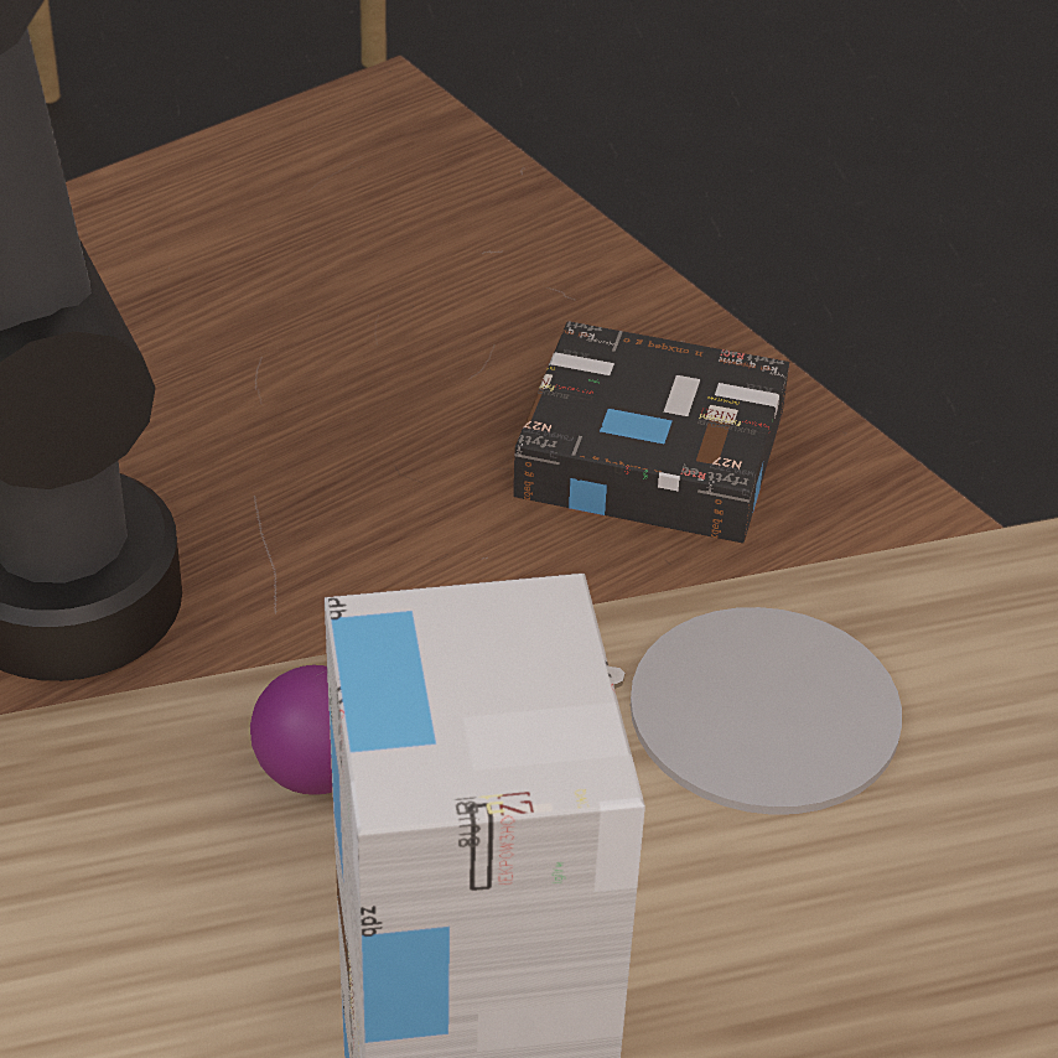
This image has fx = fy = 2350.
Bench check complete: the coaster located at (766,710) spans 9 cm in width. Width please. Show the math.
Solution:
Physical span ≈ 9.0 cm (your figure)
So the width is 9.0 cm.
